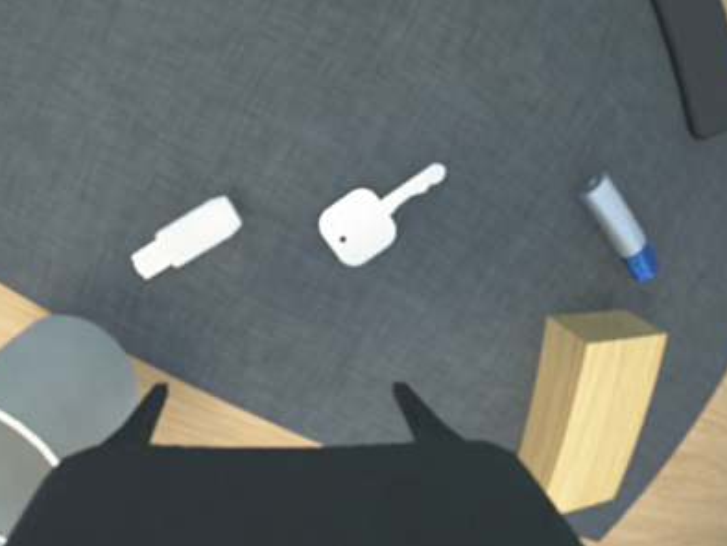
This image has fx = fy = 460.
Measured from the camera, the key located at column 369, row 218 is 20 centimeters away.
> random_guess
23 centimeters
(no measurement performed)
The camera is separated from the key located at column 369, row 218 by 20 centimeters.
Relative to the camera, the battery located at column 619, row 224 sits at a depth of 20.9 centimeters.
